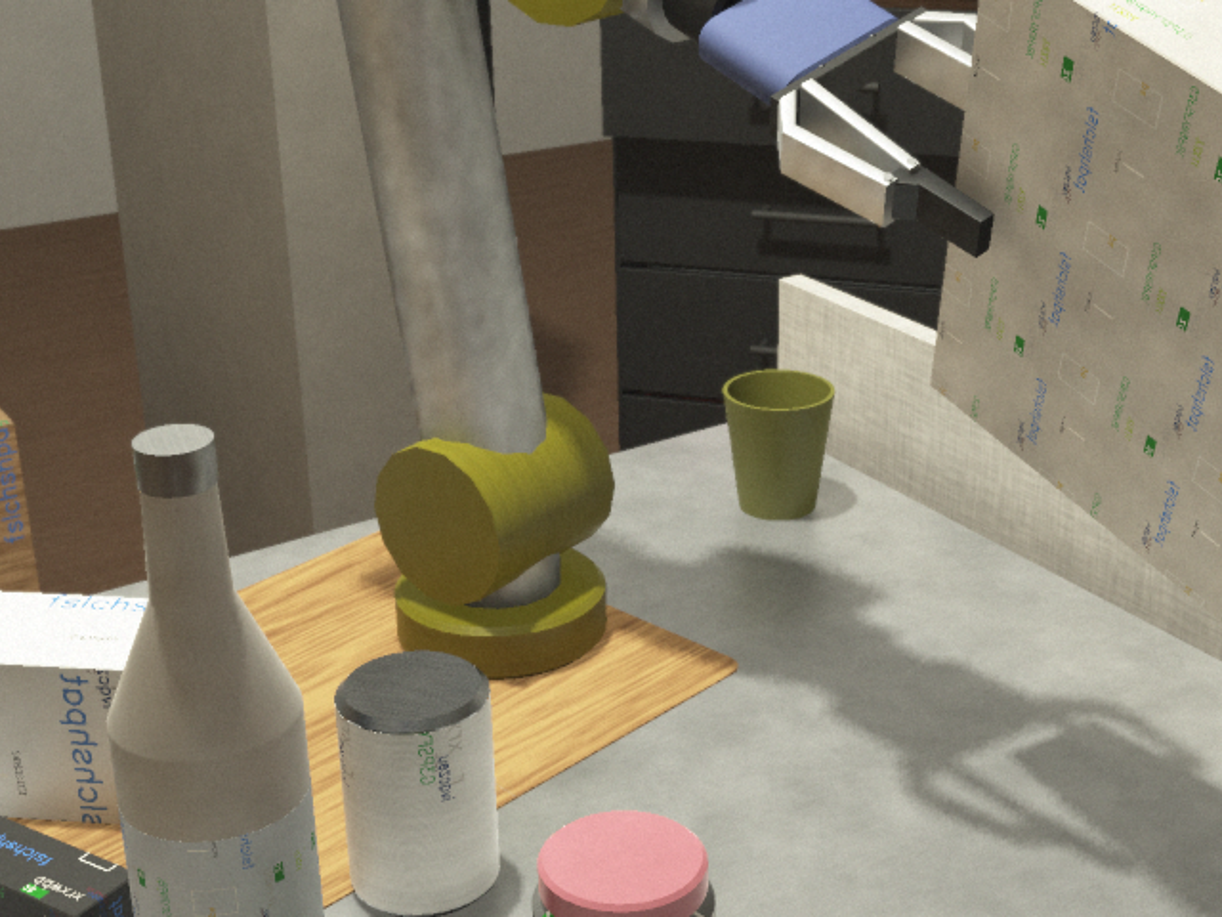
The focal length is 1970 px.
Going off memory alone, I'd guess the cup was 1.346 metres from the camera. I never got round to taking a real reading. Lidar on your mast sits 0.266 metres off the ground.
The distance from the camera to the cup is 1.32 metres.
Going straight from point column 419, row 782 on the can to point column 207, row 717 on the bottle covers 0.194 metres.
